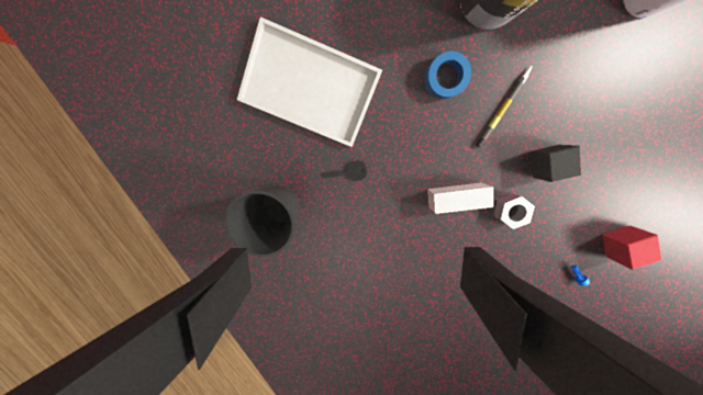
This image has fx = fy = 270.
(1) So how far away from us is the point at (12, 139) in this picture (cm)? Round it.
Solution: 99 cm
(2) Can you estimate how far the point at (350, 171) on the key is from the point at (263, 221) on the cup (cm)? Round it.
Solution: 14 cm
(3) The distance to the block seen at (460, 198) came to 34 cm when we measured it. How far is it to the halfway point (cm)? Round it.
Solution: 17 cm
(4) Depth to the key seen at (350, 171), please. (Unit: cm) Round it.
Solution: 36 cm
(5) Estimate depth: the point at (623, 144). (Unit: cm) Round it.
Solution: 35 cm
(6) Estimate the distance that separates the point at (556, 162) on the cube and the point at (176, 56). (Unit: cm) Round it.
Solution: 49 cm
